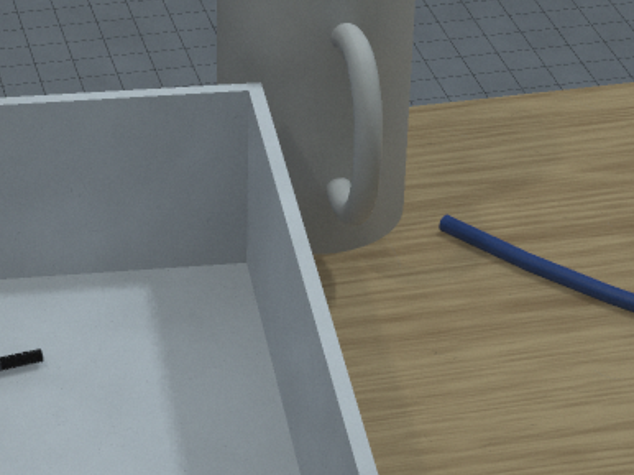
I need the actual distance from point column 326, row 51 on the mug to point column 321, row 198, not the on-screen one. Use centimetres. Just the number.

6

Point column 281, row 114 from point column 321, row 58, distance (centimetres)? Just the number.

2.7

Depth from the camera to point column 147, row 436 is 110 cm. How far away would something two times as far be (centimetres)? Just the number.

220

